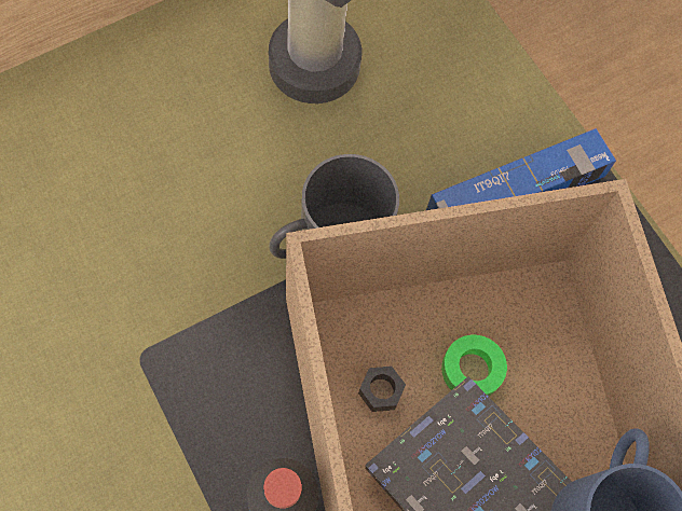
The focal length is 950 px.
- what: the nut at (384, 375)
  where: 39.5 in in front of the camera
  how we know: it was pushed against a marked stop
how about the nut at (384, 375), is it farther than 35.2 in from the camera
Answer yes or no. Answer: yes
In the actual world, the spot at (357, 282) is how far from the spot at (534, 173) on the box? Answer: I get 9.5 in.
